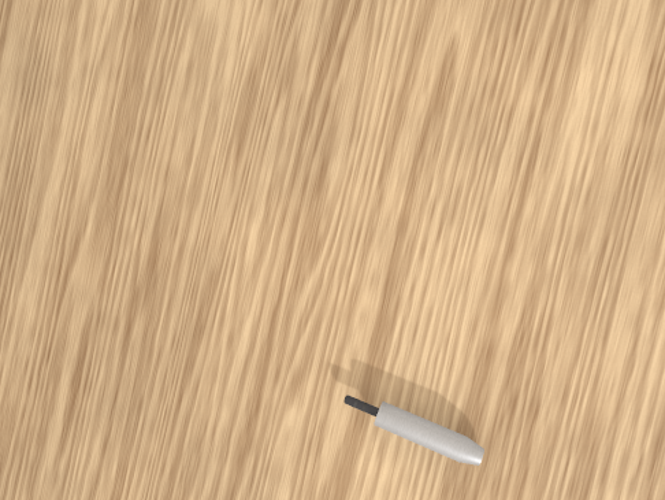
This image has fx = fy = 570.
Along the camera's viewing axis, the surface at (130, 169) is 25.3 centimeters out.
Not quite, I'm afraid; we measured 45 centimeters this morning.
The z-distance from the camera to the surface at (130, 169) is 45 centimeters.
